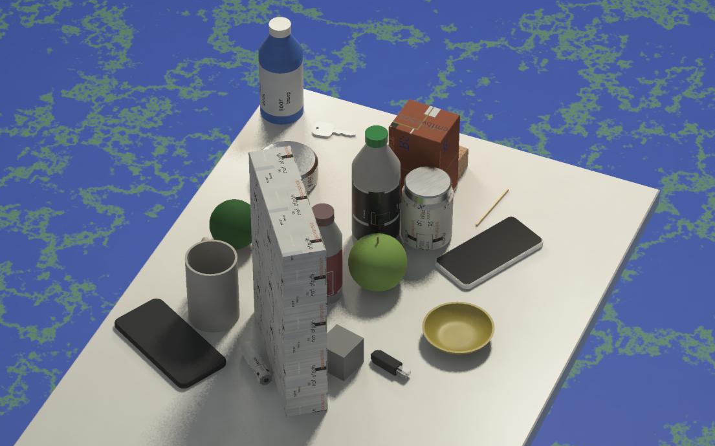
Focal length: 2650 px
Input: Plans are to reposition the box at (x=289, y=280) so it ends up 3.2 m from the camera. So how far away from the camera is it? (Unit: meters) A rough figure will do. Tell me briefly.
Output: Maybe 3.1 m.
